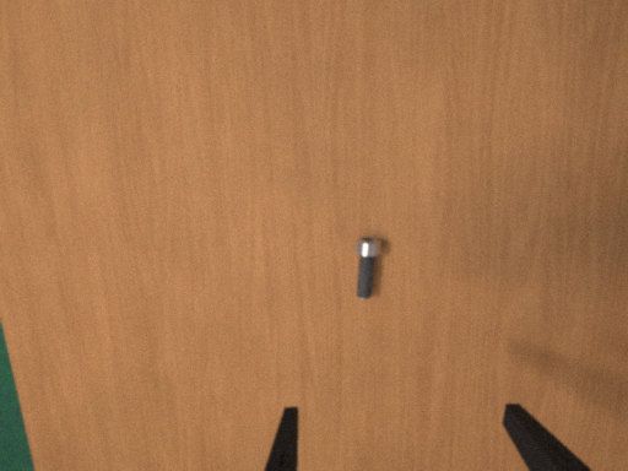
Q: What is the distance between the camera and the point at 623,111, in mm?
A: 182mm
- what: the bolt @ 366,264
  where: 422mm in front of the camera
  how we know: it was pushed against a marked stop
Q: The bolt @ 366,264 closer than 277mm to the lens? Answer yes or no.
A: no
